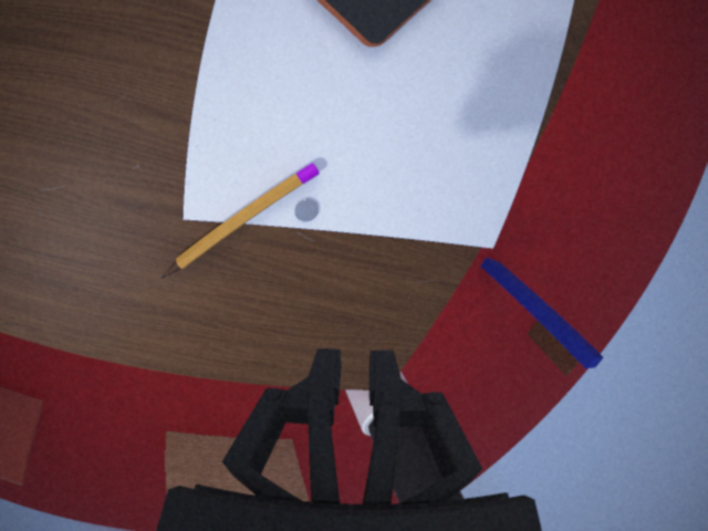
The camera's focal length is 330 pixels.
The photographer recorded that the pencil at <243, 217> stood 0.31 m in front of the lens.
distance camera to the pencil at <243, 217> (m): 0.31
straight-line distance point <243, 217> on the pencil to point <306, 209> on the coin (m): 0.07
